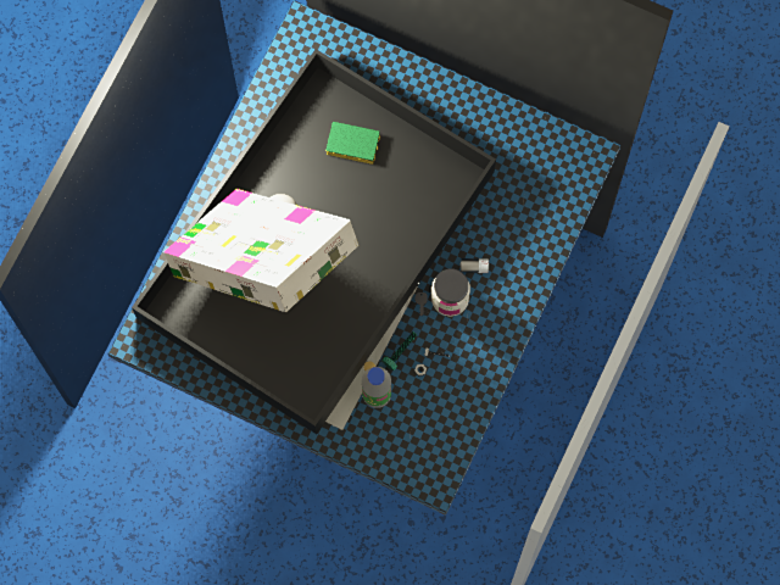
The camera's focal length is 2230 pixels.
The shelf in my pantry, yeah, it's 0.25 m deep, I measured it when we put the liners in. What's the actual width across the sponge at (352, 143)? Probably around 0.06 m.
